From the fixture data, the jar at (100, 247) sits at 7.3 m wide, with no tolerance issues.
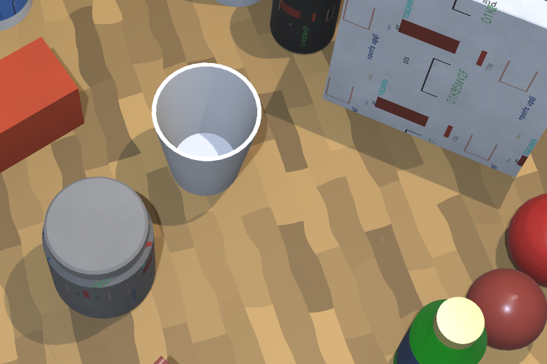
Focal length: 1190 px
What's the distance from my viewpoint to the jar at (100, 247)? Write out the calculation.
7.3 m can't be right, so I'll go by the picture.
Real size ≈ 7.3 cm
Edges: (48, 263), (153, 230)
Apparent size = √((153 - 48)² + (263 - 230)²) = 110 px
Depth = focal length · real size / apparent size = 1190 · 7.3 / 110 = 79.0 cm
